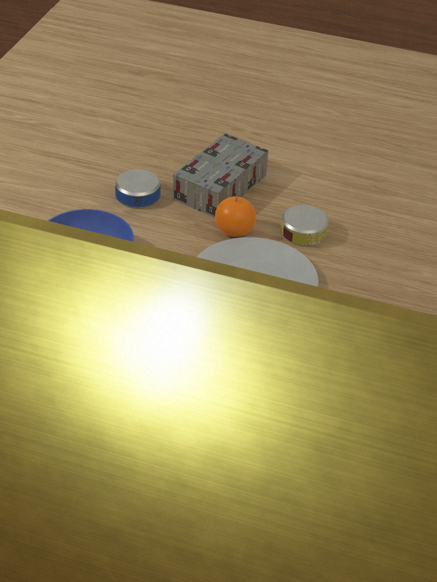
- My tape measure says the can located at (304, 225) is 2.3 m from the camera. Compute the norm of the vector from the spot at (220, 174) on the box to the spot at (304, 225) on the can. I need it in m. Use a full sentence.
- Going straight from the spot at (220, 174) on the box to the spot at (304, 225) on the can covers 0.22 m.
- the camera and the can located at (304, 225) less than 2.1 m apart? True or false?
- false
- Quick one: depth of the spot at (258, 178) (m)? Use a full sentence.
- The camera is separated from the spot at (258, 178) by 2.47 m.
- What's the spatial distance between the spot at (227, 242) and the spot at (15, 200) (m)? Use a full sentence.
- The vector from the spot at (227, 242) to the spot at (15, 200) has a length of 0.47 m.
